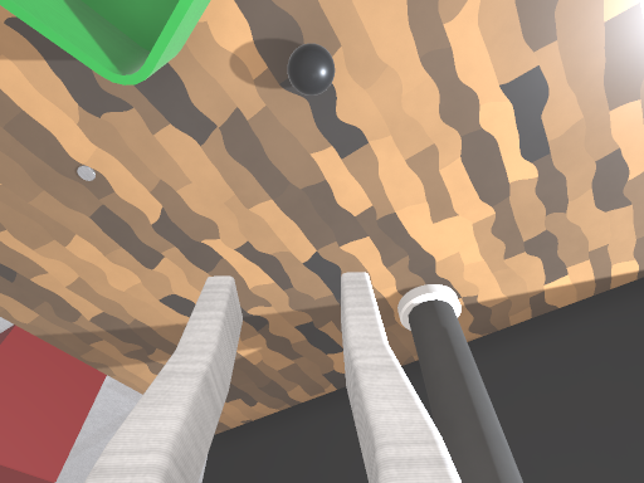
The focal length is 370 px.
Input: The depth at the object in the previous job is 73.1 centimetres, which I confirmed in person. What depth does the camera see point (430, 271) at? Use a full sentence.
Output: Point (430, 271) is at a depth of 51.8 centimetres.
